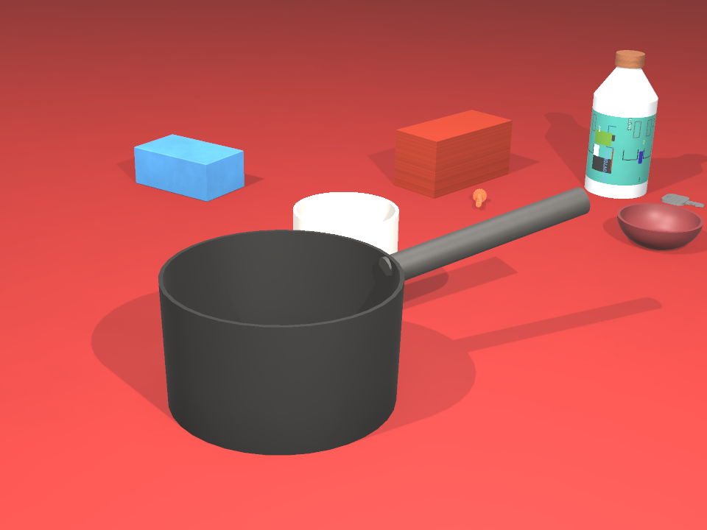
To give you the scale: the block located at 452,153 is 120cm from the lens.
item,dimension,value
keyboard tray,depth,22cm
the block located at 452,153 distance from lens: 120cm.
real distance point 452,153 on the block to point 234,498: 60cm.
